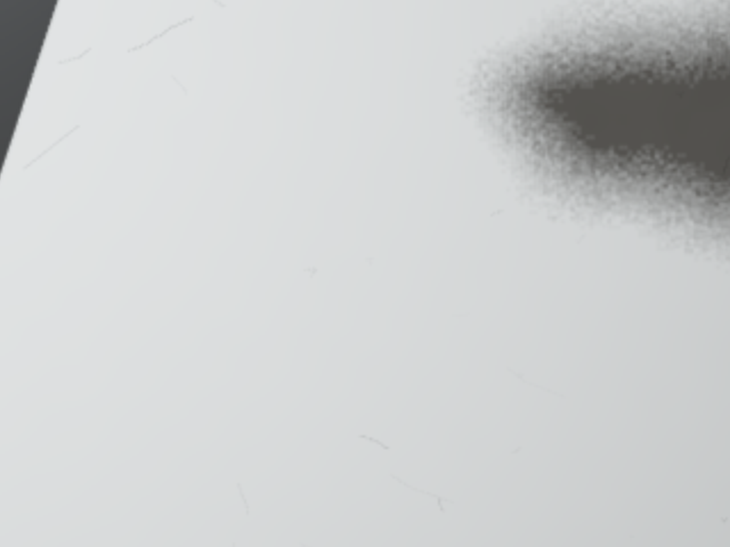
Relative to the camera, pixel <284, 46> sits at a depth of 0.313 meters.
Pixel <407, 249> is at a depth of 0.344 meters.
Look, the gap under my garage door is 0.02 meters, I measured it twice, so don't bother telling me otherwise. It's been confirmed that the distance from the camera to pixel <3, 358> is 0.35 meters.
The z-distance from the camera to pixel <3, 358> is 0.35 meters.
